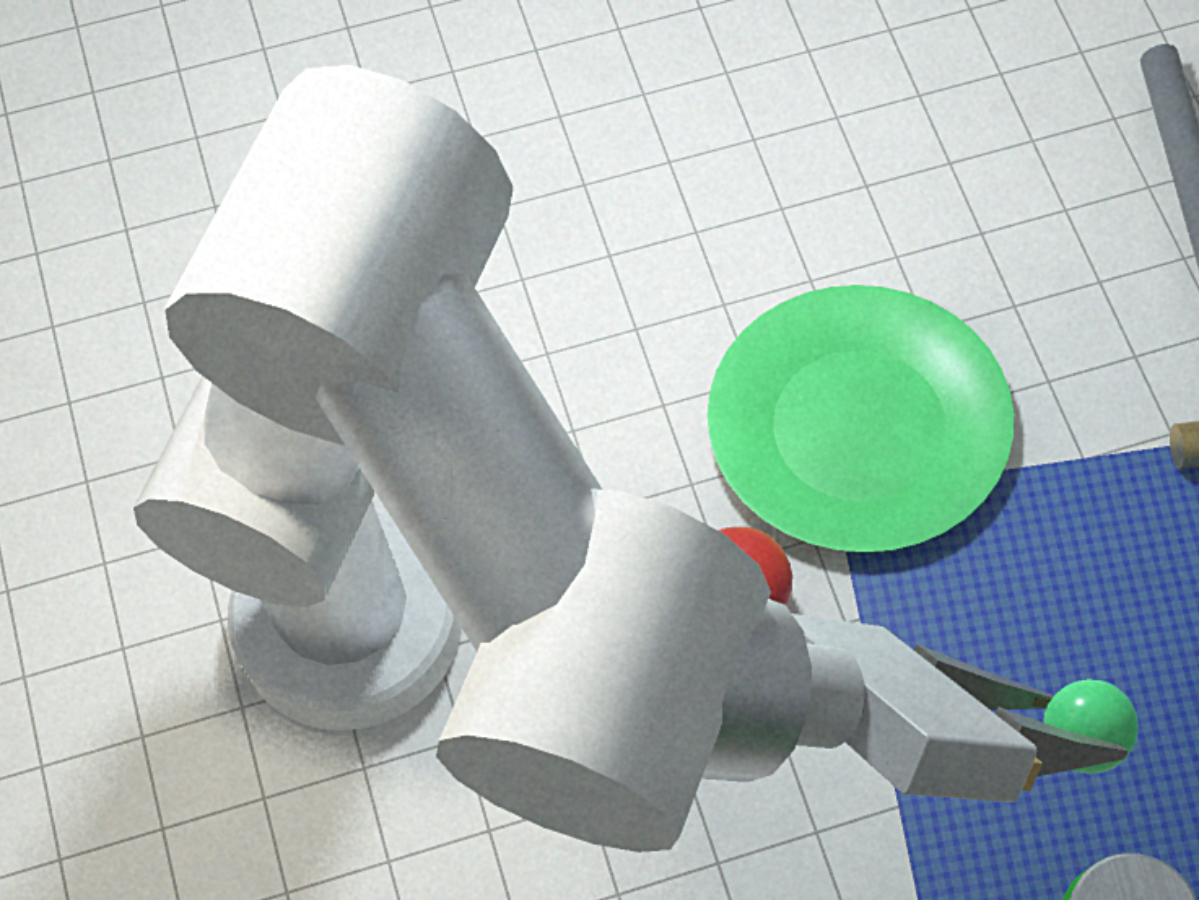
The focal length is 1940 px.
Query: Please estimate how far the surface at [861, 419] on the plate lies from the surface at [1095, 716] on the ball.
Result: 0.346 meters
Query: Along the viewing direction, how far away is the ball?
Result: 0.866 meters
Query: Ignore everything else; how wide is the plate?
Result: 0.179 meters
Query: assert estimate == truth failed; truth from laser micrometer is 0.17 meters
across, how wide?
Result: 0.17 meters
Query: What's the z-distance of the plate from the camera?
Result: 1.098 meters
